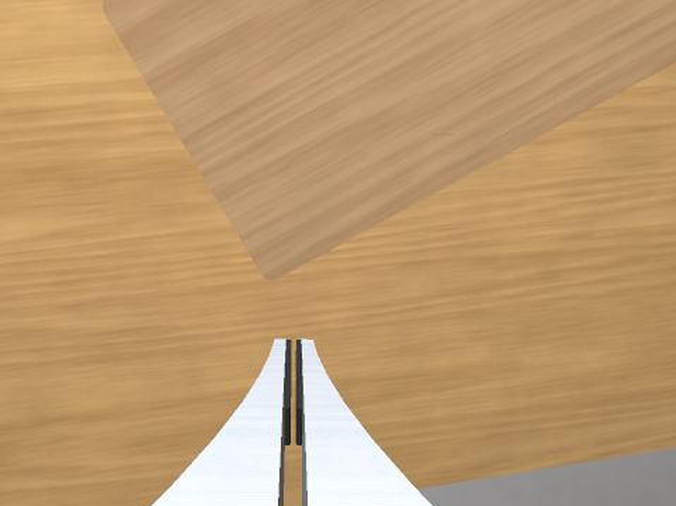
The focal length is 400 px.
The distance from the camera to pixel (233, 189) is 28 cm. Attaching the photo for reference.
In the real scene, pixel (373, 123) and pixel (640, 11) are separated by 21 cm, point to point.
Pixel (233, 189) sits 28 cm from the camera.
